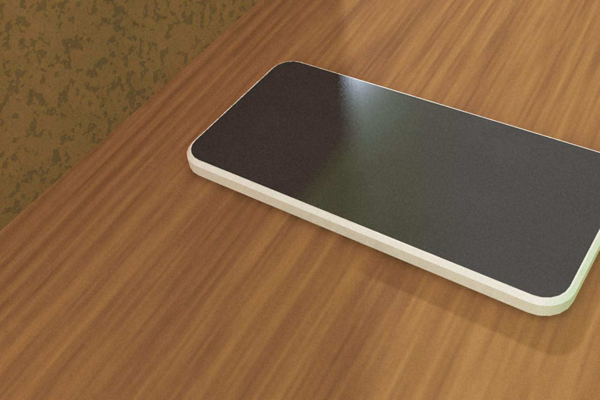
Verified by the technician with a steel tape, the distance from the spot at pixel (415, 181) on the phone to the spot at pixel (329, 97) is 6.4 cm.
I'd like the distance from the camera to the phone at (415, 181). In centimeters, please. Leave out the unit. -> 28.1
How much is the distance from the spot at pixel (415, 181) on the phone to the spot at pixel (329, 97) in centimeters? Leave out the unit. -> 6.4
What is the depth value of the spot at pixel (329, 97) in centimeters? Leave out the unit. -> 32.3
